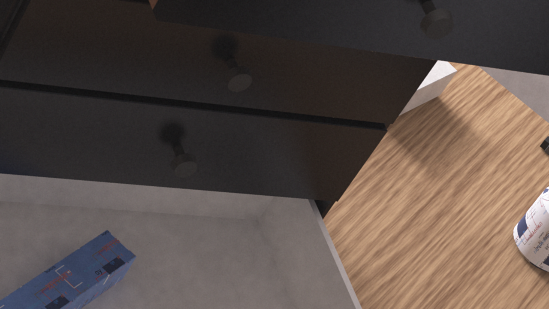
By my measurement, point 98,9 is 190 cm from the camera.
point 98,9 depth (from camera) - 190 cm
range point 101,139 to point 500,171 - 93 cm
